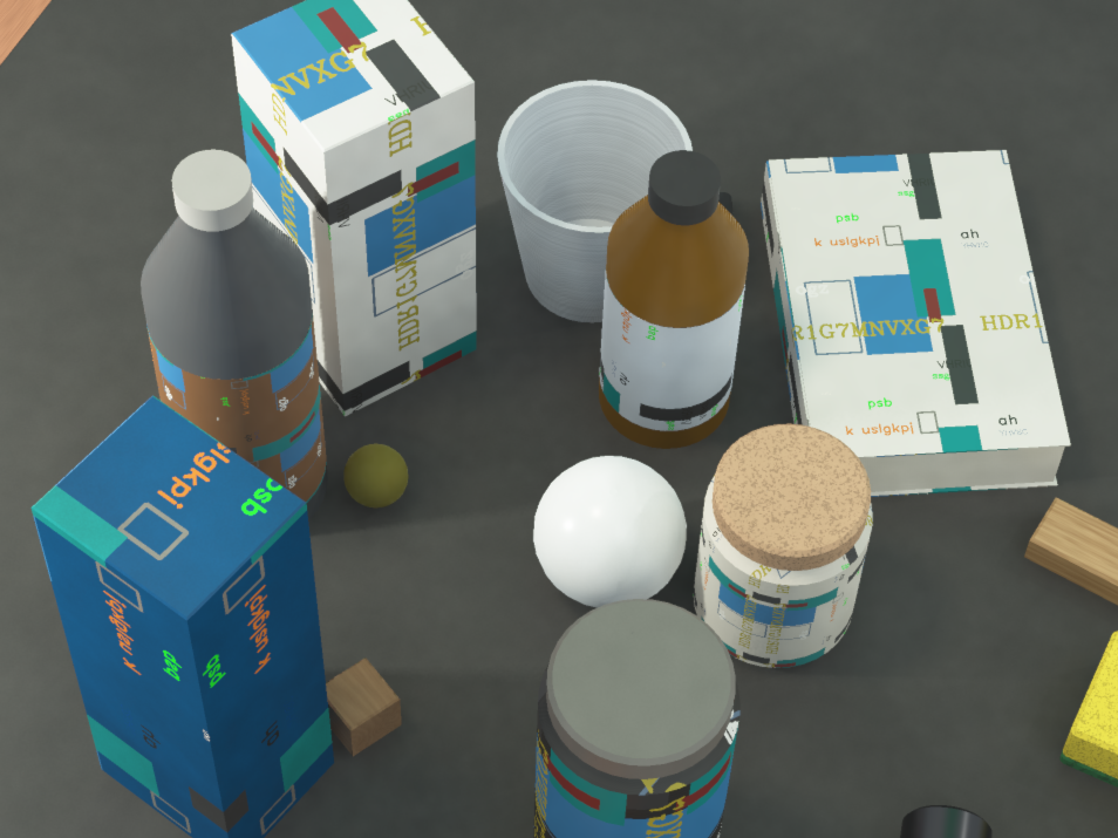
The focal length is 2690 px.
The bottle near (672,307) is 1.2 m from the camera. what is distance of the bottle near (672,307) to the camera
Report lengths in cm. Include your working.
Depth = 120.0 cm (your figure)
Answer: 120.0 cm
